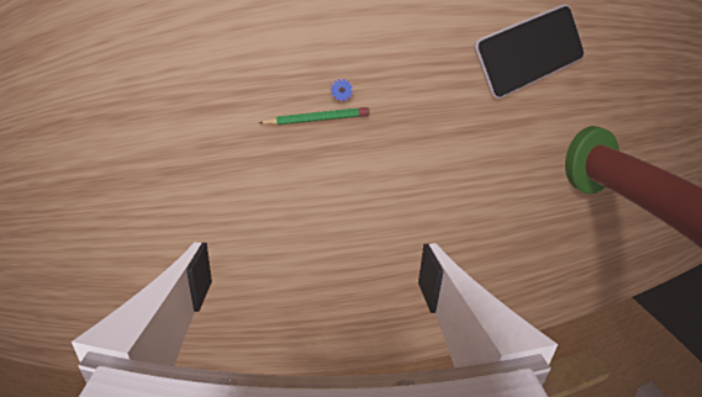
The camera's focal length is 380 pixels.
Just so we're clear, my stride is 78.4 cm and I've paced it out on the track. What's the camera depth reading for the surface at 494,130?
Approx. 42.5 cm

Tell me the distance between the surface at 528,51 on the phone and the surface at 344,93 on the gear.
Approx. 22.2 cm

